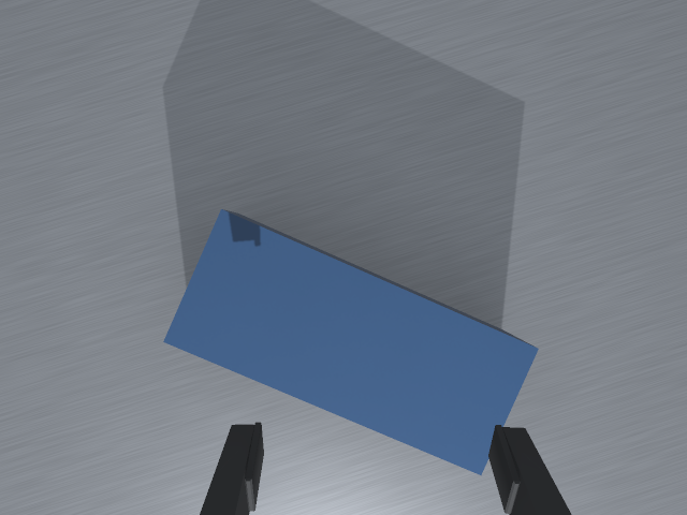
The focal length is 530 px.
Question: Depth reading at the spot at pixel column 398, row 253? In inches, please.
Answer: 7 inches

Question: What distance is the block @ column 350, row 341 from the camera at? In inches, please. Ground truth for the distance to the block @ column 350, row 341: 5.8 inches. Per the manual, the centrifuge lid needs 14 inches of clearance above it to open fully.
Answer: 5.8 inches

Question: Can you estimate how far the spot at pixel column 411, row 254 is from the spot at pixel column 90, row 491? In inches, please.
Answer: 5.3 inches

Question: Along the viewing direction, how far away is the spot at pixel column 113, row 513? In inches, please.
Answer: 7 inches

